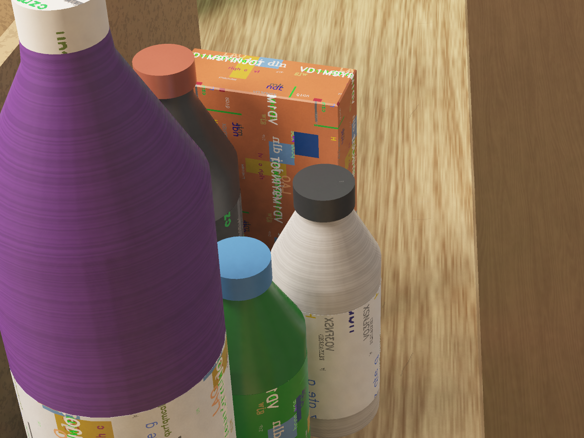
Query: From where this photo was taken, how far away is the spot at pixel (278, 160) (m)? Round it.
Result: 0.63 m.
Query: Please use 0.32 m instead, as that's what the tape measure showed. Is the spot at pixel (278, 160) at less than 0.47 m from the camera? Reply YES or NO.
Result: YES.
